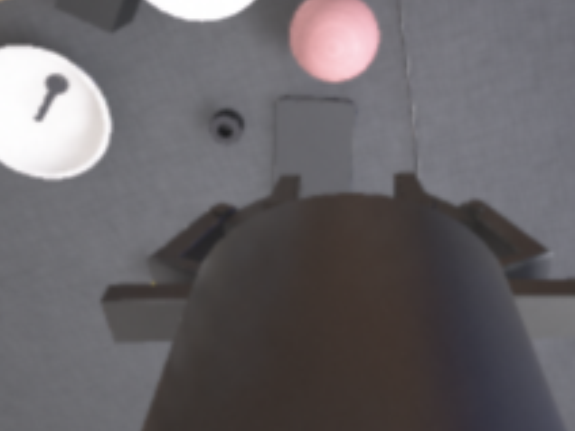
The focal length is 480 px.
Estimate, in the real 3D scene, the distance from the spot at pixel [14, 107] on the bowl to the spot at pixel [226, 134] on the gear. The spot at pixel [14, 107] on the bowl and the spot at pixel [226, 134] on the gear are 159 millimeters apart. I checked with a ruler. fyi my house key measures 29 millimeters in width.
159 millimeters
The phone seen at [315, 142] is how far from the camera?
368 millimeters
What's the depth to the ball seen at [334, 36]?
270 millimeters
